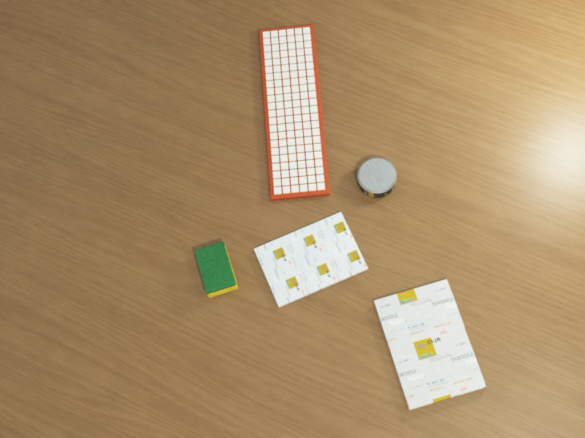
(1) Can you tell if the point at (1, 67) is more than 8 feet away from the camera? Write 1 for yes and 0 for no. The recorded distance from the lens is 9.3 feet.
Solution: 1
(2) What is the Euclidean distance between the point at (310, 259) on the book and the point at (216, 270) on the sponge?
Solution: I get 0.9 feet.
